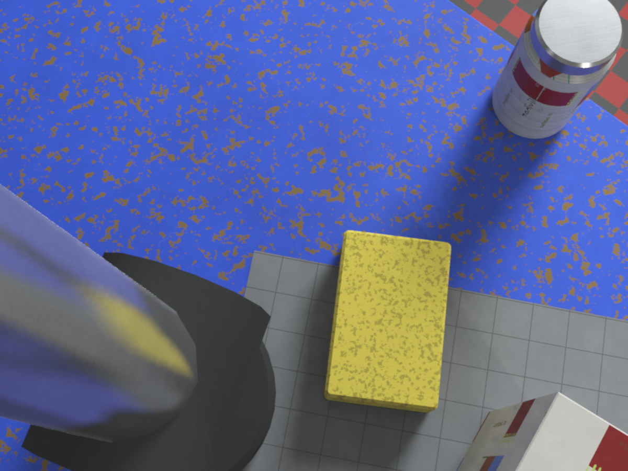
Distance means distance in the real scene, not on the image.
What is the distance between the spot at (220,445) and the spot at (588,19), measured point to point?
34.3cm
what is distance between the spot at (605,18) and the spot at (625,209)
15.6cm
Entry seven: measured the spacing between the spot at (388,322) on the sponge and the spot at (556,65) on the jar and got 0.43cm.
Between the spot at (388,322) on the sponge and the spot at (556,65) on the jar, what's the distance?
0.43cm can't be right. It looks like about 19.7cm.
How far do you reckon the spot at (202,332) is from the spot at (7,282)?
18.3cm
